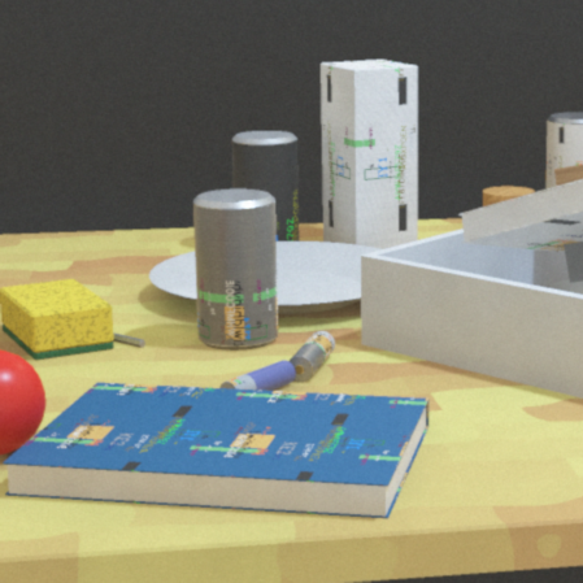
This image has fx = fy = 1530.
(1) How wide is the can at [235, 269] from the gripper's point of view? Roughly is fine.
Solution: Around 0.06 meters
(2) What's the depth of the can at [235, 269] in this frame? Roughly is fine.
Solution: Around 1.22 meters
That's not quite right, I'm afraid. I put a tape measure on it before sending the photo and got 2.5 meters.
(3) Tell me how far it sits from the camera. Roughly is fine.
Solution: 2.5 meters
